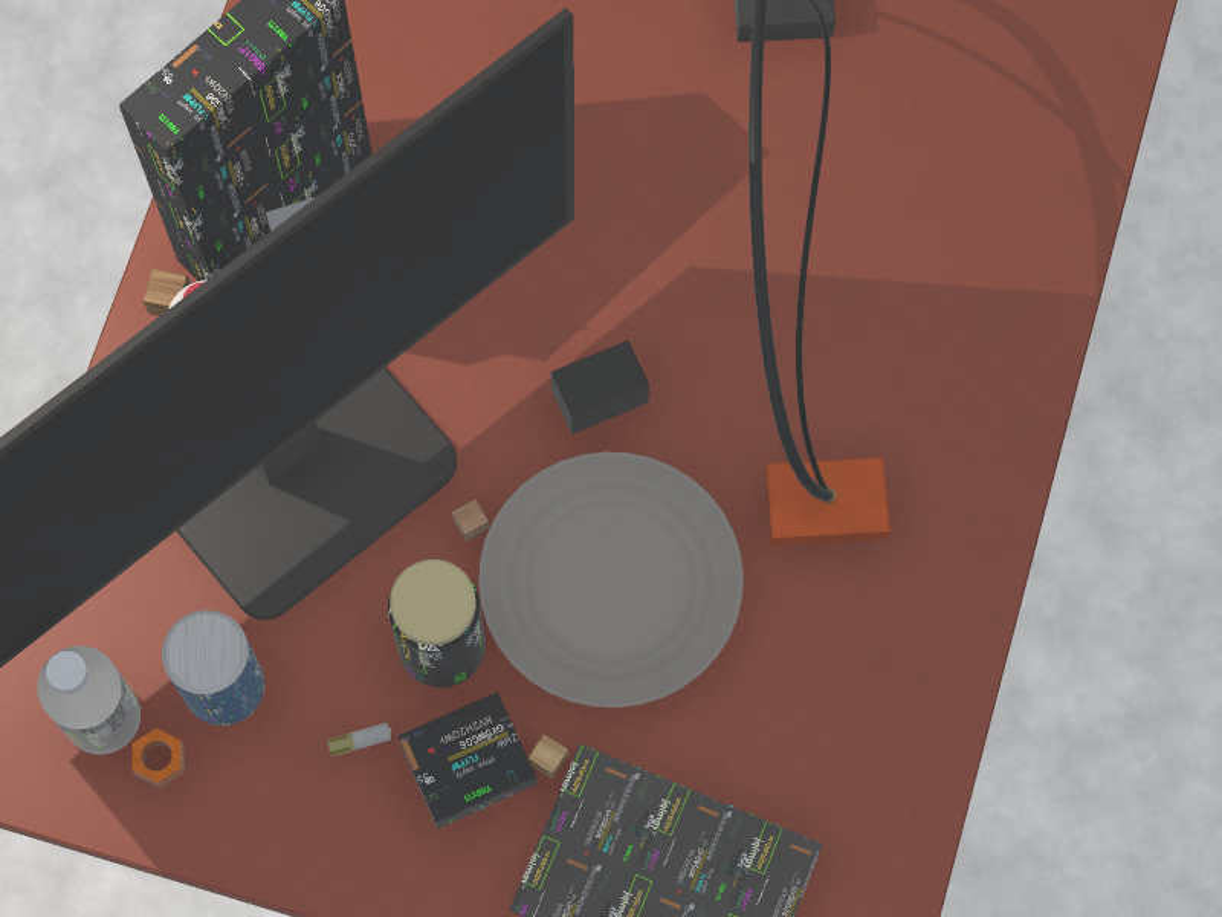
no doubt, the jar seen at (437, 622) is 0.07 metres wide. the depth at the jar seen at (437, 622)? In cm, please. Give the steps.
True size ~ 7.0 cm (your figure)
Endpoints: (393, 629), (480, 617)
Size in pixels = sqrt((480 - 393)**2 + (629 - 617)**2) = 88 px
Focal length ~ 2710 px
Depth = focal length * true size / size in pixels = 2710 * 7.0 / 88 = 215.6 cm
